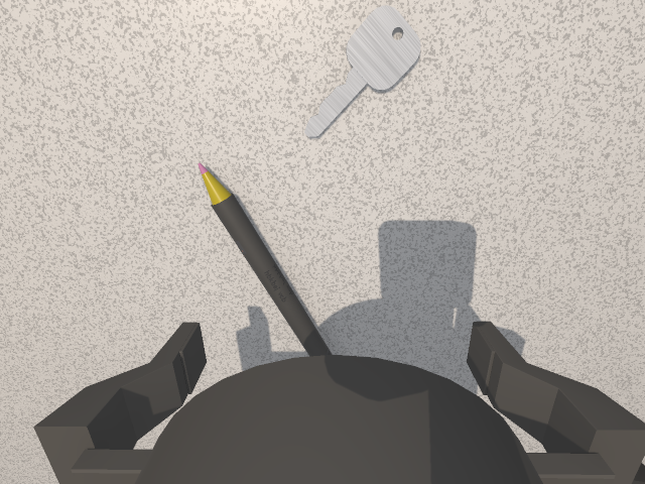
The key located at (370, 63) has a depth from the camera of 12.9 cm.
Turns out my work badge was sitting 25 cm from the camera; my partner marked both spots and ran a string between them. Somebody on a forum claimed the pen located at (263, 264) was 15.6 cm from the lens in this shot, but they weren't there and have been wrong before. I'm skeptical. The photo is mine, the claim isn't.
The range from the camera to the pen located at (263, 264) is 15.9 cm.
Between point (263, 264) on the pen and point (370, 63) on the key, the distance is 9.3 cm.
